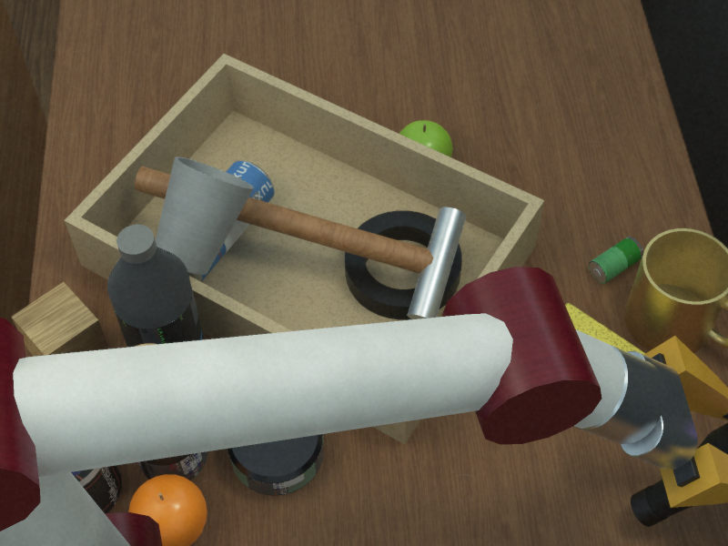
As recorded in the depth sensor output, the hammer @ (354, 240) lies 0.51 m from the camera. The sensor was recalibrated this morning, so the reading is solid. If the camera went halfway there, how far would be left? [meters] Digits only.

0.255

